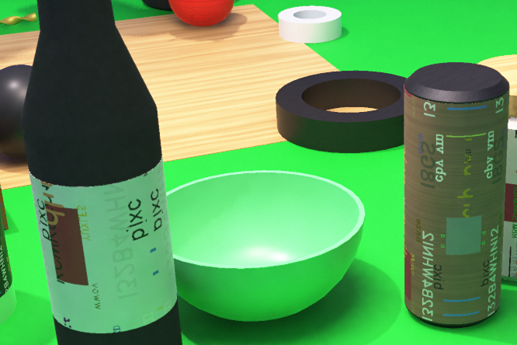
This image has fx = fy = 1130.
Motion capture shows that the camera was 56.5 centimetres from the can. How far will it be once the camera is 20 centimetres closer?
Going by the figure you gave, it's 36.5 centimetres.

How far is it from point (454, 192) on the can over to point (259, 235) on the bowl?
It comes to 15.3 centimetres.

